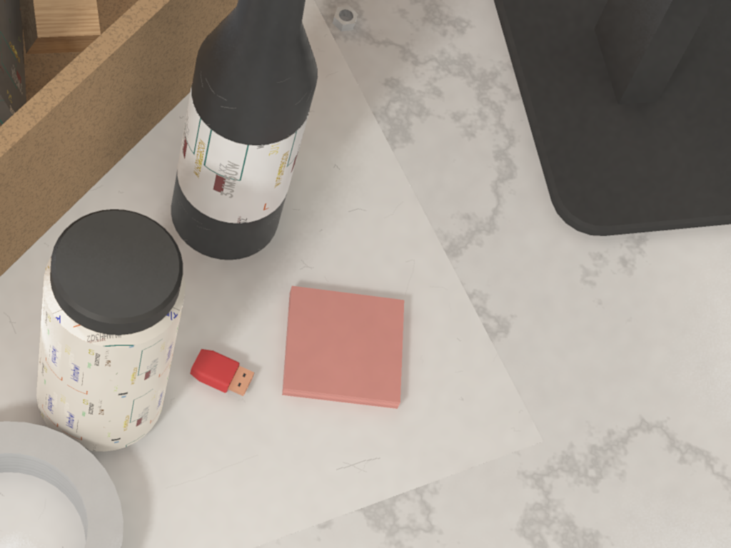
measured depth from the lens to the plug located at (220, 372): 38.6 in
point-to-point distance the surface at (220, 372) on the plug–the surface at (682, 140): 12.5 in
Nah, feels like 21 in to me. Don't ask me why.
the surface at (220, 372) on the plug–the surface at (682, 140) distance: 12.5 in
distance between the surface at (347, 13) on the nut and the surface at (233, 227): 7.4 in
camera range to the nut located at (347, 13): 44 in
